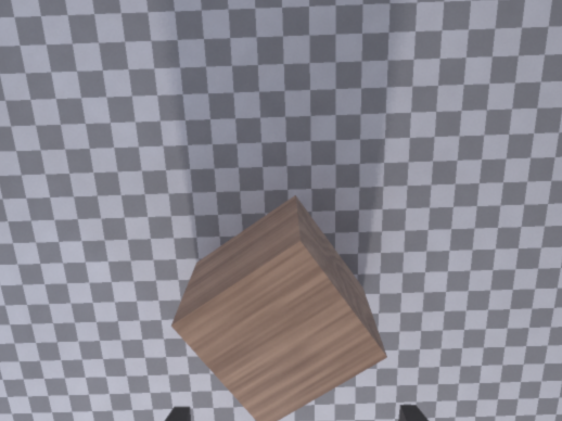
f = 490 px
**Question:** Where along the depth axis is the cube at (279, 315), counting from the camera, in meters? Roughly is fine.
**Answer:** 0.17 meters.

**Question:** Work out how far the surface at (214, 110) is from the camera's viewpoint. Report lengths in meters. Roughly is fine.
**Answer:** The camera is 0.21 meters from the surface at (214, 110).

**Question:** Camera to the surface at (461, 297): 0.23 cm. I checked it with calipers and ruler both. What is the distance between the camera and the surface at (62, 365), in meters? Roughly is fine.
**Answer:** That's 0.24 meters.

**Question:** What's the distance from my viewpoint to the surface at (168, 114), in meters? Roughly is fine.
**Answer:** 0.21 meters from the camera.

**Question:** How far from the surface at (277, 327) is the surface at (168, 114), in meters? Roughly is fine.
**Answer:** About 0.1 meters apart.

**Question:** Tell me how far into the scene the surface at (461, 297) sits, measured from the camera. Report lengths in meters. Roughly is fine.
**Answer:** Roughly 0.23 meters. The 0.23 cm figure must have the wrong number or unit.

